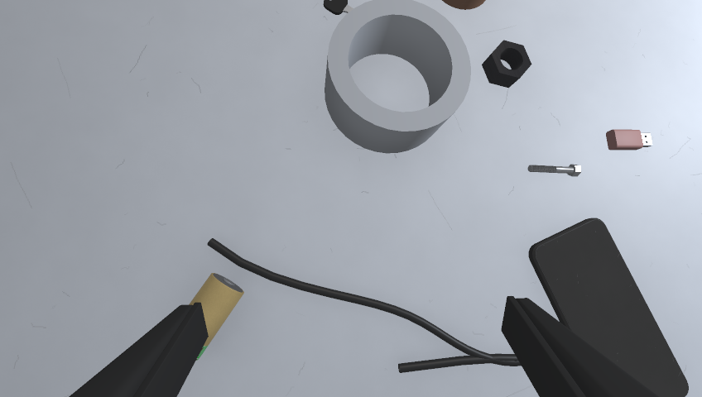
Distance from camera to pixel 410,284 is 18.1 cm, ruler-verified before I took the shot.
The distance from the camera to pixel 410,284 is 18.1 cm.
